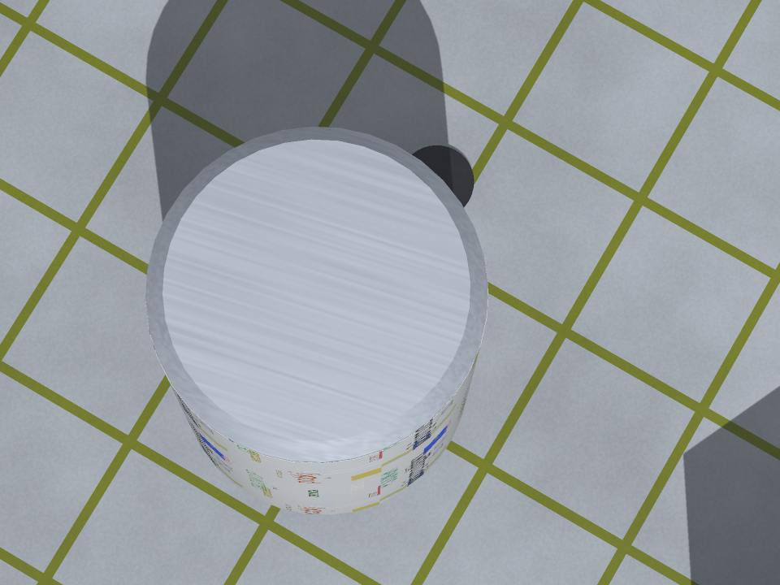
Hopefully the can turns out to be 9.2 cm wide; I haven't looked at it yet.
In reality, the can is 7.3 cm wide.
